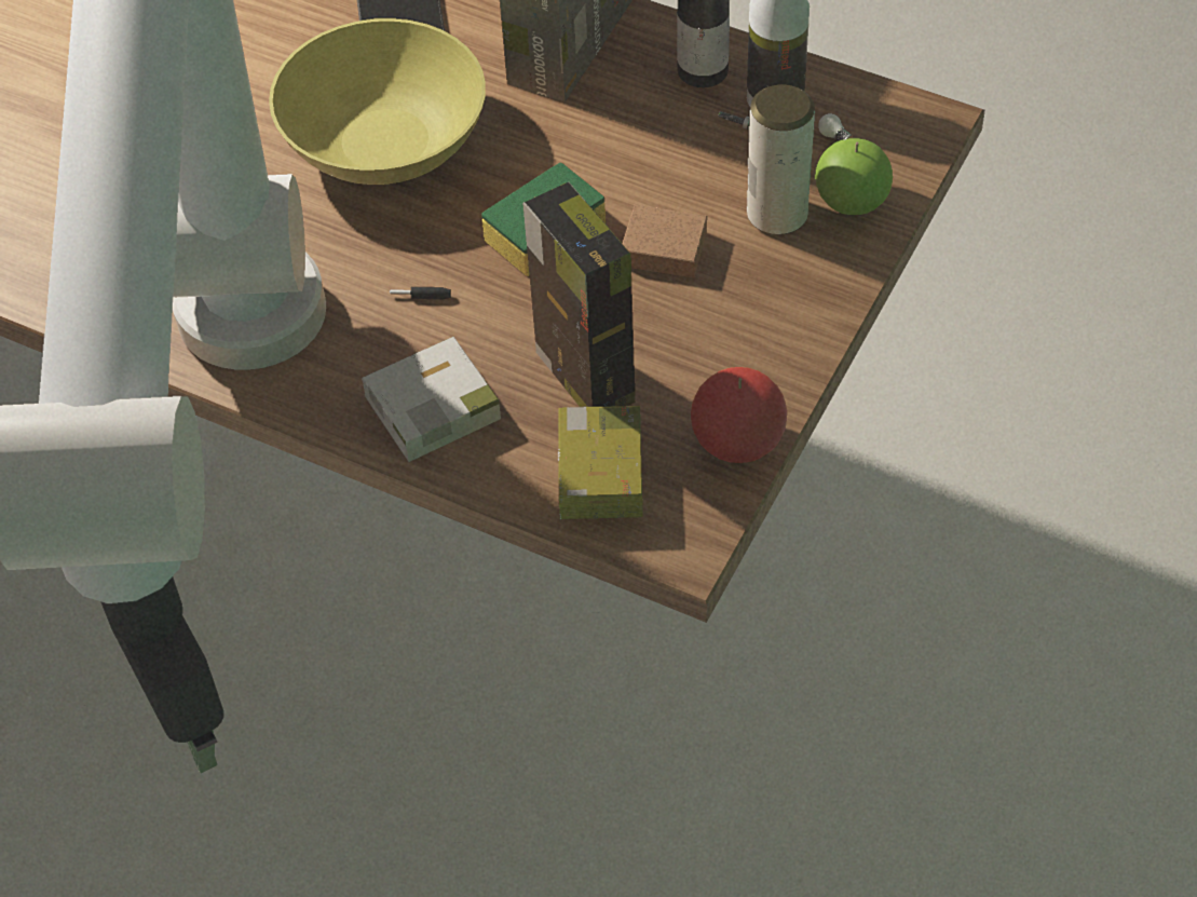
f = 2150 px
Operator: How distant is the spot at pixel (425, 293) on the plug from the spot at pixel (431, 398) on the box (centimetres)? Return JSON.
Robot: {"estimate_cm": 13}
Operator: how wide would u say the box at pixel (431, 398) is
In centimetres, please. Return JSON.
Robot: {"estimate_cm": 9}
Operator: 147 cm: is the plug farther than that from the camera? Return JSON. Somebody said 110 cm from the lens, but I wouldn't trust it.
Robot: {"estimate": true}
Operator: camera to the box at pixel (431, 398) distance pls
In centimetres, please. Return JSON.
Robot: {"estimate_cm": 173}
